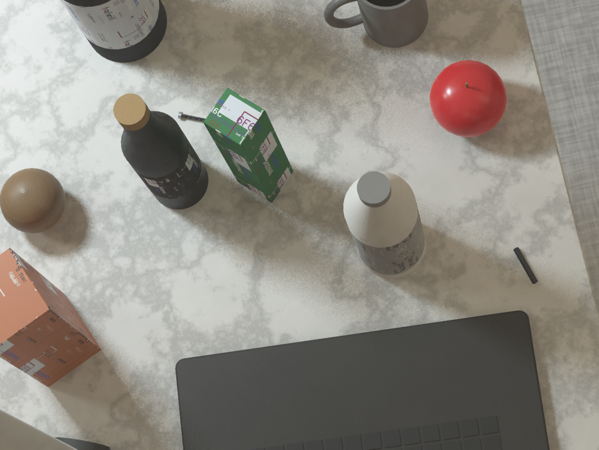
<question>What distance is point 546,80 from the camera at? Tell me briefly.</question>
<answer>Relative to the camera, point 546,80 sits at a depth of 2.68 m.</answer>
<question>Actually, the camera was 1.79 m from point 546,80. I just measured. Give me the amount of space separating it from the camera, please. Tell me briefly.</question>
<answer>Relative to the camera, point 546,80 sits at a depth of 1.79 m.</answer>
